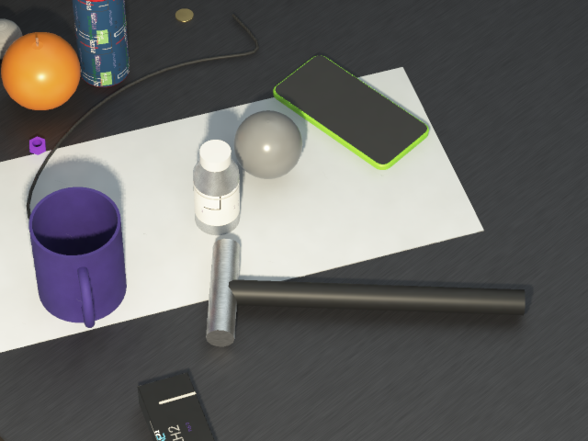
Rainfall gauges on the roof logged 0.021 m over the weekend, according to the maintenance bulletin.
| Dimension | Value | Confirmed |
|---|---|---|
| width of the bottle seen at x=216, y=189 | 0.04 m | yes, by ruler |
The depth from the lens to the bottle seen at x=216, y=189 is 1.79 m.
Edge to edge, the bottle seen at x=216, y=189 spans 0.04 m.
